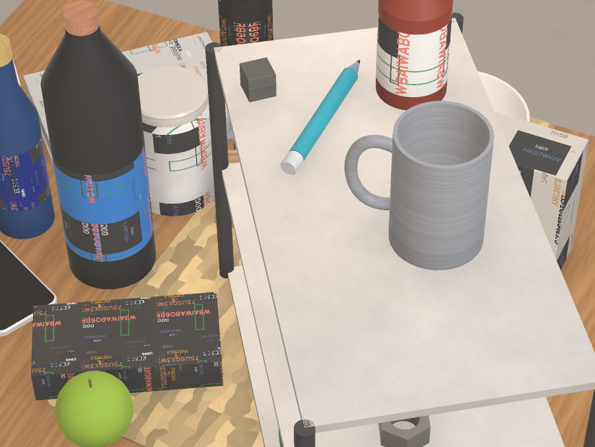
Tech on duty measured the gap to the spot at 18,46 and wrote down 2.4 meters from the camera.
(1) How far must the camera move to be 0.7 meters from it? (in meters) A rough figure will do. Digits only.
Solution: 1.7
